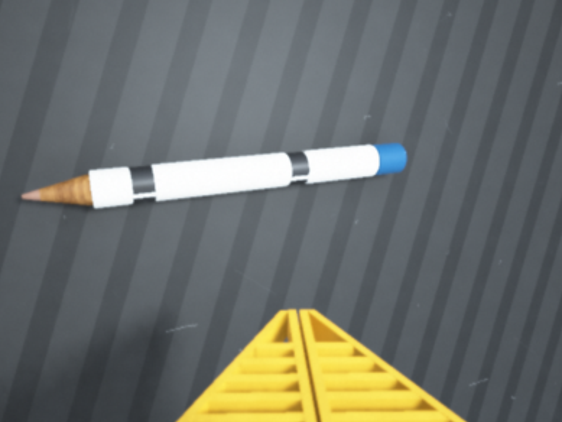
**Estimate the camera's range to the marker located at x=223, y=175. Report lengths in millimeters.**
Estimated at 154 millimeters.

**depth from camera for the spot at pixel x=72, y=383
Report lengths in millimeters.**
Depth: 152 millimeters.

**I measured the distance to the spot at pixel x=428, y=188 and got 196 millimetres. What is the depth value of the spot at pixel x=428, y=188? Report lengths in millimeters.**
From what you told me, 196 millimeters.

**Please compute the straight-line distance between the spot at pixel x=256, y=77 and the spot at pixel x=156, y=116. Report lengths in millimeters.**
It comes to 38 millimeters.

